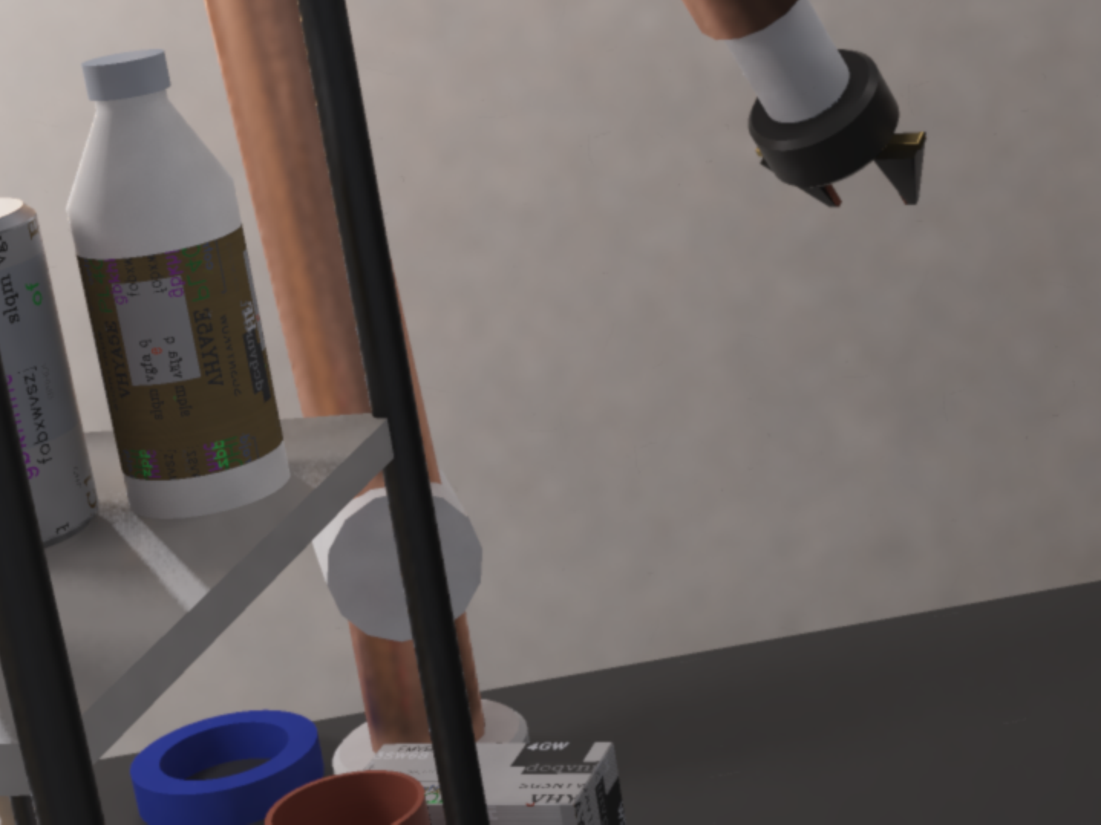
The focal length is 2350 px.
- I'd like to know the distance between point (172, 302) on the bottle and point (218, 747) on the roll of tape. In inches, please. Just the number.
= 24.9
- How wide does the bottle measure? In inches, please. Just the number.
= 2.4
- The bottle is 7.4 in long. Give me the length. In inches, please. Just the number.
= 7.4
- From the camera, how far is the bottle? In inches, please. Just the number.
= 36.7
